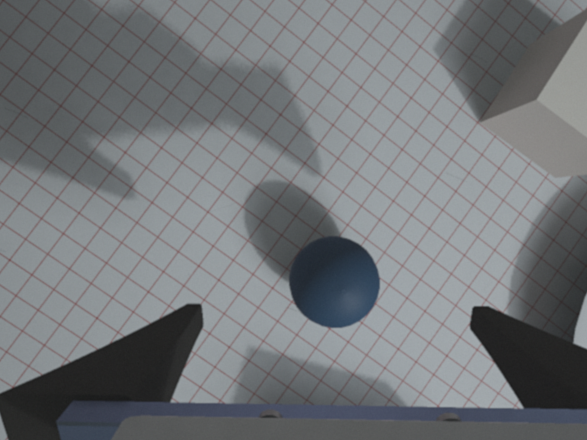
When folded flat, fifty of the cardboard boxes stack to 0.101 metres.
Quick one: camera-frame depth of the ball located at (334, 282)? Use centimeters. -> 13.4
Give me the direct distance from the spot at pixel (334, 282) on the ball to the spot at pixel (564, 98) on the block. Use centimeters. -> 12.7
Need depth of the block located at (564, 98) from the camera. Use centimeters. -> 14.2
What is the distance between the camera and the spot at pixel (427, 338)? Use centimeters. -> 18.1
